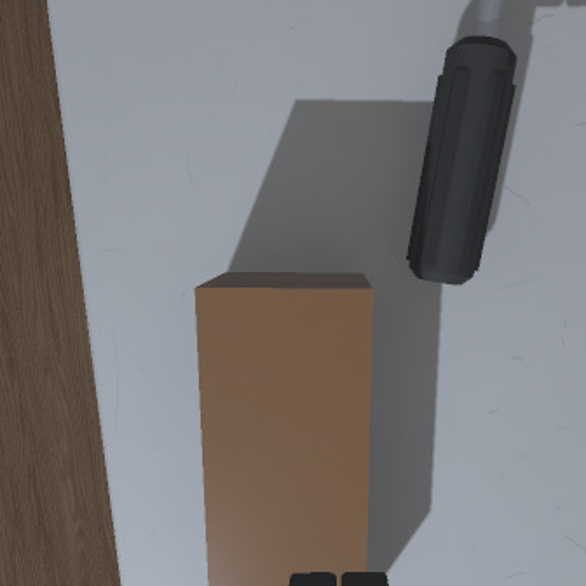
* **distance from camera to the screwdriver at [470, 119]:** 0.162 m
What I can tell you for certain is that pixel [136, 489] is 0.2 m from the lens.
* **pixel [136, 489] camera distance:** 0.2 m
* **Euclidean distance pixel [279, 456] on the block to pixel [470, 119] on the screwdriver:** 0.104 m
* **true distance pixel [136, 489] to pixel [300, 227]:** 0.107 m
